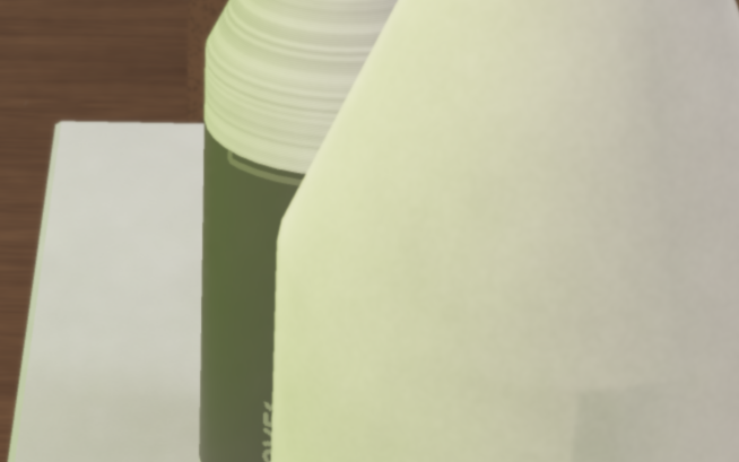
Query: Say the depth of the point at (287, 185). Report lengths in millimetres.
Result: 601
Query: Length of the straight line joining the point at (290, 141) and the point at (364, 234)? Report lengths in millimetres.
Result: 235
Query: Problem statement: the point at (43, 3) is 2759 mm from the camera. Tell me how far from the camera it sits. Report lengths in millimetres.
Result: 2759
